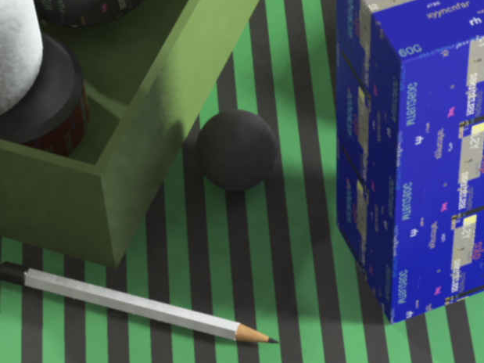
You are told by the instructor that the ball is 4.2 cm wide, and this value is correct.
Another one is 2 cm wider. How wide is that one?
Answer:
6.2 cm.
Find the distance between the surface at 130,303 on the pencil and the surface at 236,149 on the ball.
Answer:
About 9.7 cm.
